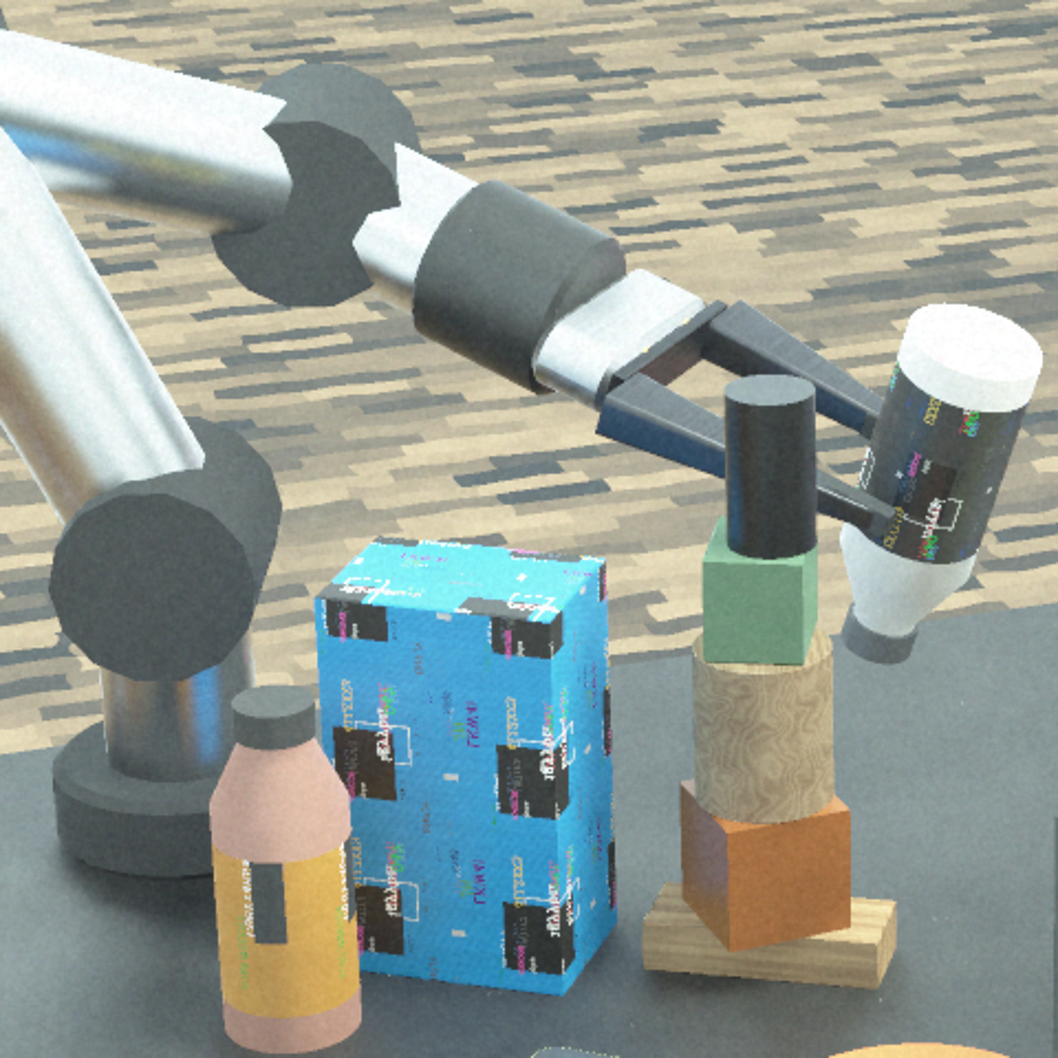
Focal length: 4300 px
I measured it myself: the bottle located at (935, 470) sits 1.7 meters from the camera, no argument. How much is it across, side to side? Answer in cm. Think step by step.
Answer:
Distance from the camera: about 170.0 cm (given)
Endpoints: (862, 464), (993, 507)
Span in pixels = sqrt((993 - 862)^2 + (507 - 464)^2) = 138 px
True span = distance from the camera * span in pixels / focal length = 170.0 * 138 / 4300 = 5.5 cm
